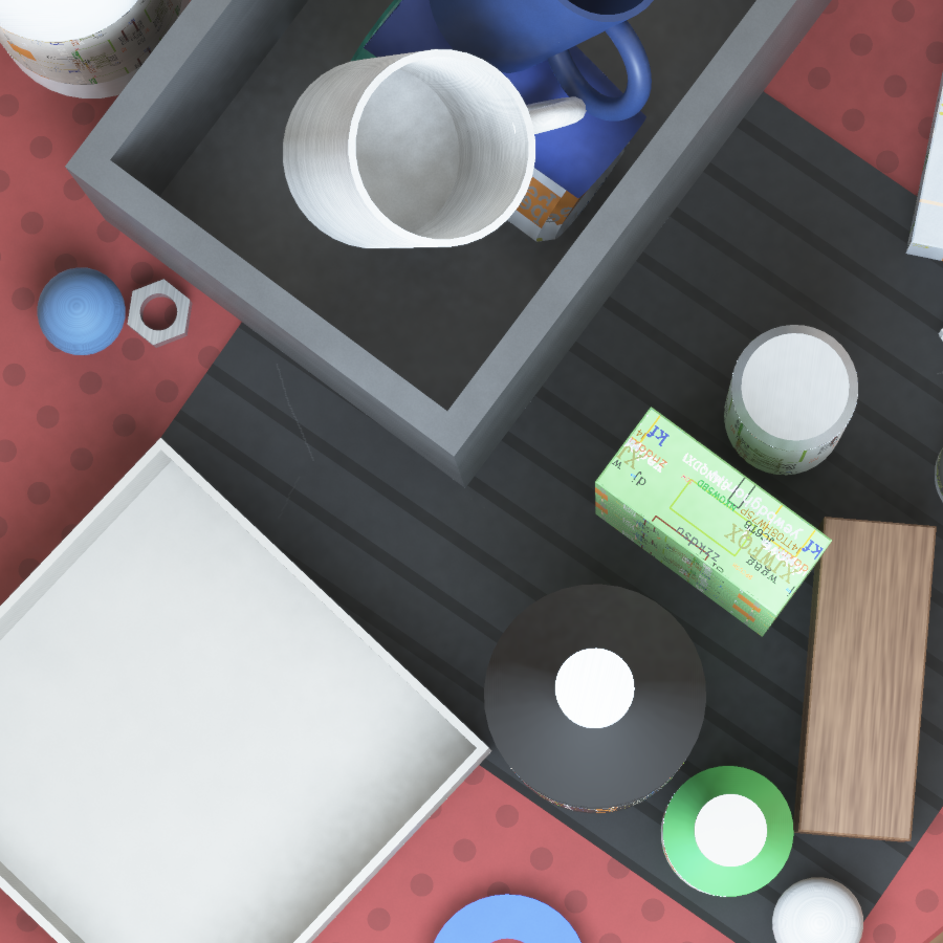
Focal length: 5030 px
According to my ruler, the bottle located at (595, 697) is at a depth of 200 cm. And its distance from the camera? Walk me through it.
Distance from the camera ~ 200.0 cm (given)
Answer: 200.0 cm
